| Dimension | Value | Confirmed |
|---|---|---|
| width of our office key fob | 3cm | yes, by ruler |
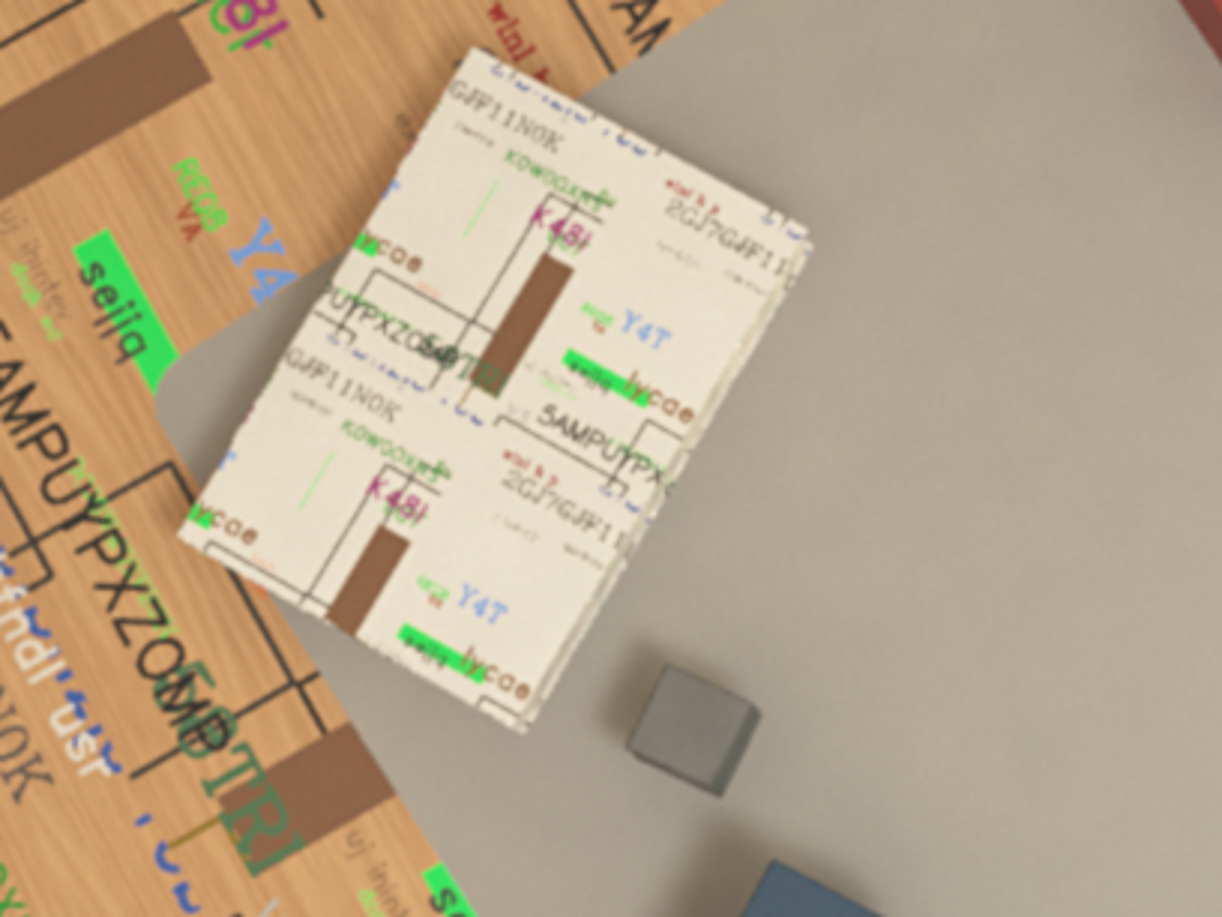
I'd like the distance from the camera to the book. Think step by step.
Actual size ≈ 13.5 cm
Opposite edges: (326, 285), (669, 488)
Size in the image = sqrt((669 - 326)^2 + (488 - 285)^2) = 399 px
Focal length ≈ 3840 px
Depth = focal length * actual size / size in the image = 3840 * 13.5 / 399 = 129.9 cm
